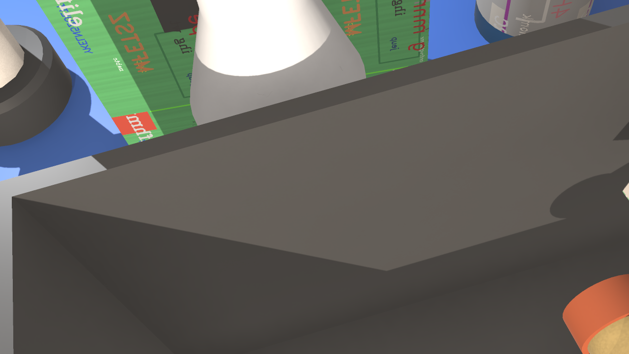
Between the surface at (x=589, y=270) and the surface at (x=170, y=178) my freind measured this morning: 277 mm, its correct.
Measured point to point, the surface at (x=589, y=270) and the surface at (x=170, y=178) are 277 mm apart.
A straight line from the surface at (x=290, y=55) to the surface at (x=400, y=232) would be 115 mm long.
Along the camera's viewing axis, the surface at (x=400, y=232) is 312 mm out.
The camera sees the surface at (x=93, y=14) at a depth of 335 mm.
